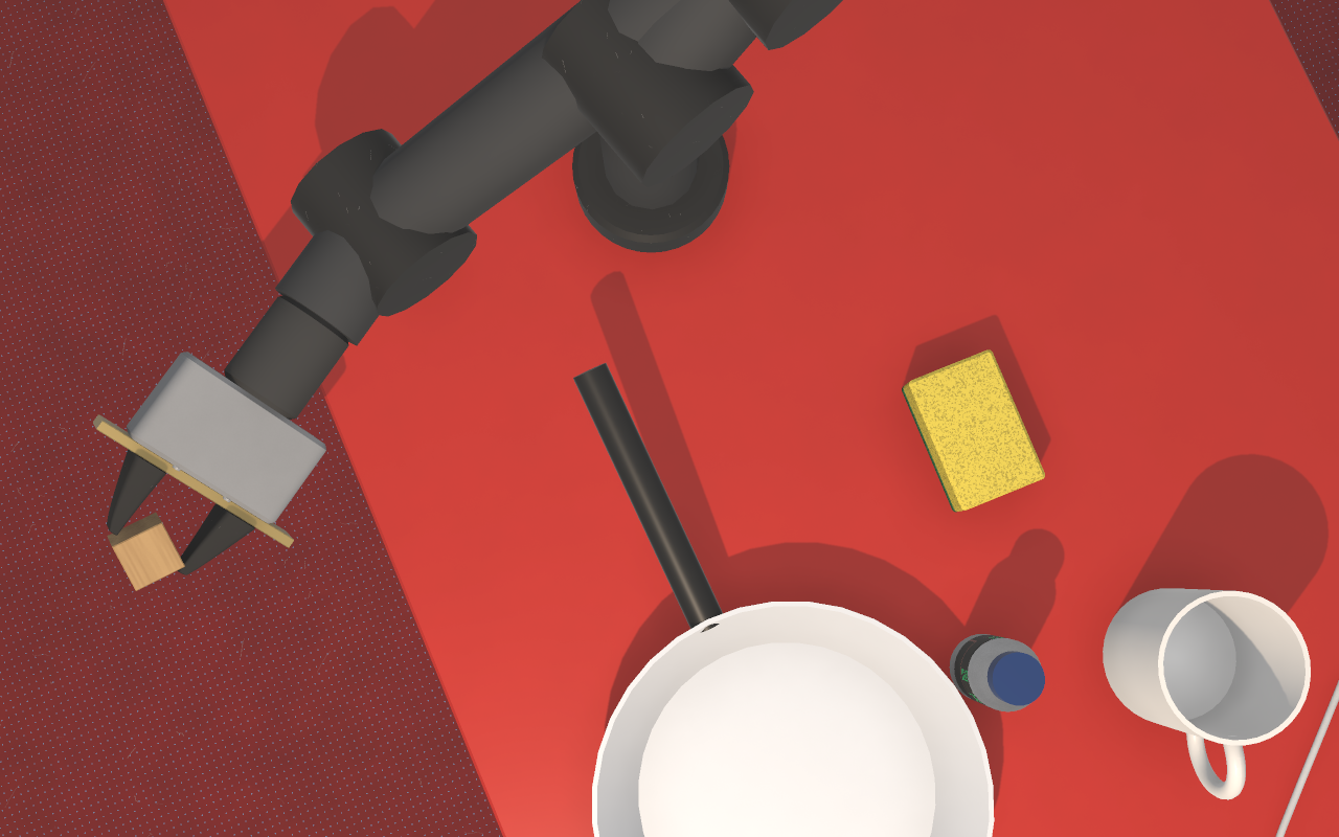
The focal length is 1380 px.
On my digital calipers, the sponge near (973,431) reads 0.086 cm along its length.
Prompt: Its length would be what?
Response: It looks closer to 0.086 m, so I'd double-check that 0.086 cm.

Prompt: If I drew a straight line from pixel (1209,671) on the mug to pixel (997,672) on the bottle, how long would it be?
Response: About 0.177 m.

